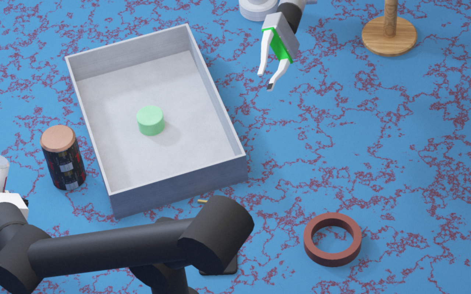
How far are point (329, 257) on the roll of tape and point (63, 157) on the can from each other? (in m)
0.52 m

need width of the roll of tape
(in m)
0.1 m

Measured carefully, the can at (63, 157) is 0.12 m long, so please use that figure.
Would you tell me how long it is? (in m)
0.12 m

